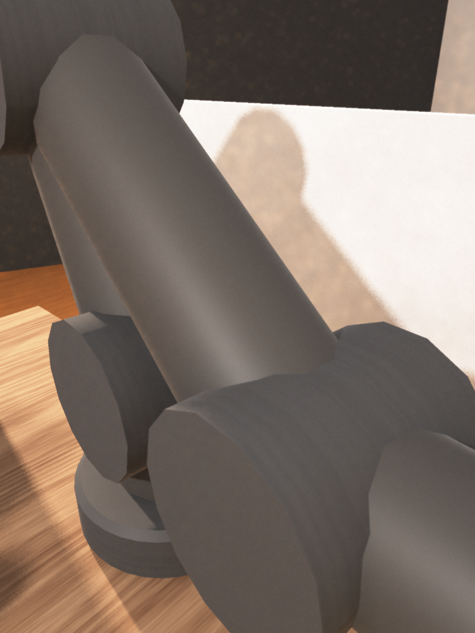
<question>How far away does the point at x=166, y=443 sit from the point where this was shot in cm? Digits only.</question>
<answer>16.6</answer>
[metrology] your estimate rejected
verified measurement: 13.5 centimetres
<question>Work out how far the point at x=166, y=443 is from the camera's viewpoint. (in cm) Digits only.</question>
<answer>13.5</answer>
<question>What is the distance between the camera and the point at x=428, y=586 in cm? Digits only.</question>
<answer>9.9</answer>
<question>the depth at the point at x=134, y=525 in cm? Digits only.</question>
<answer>20.9</answer>
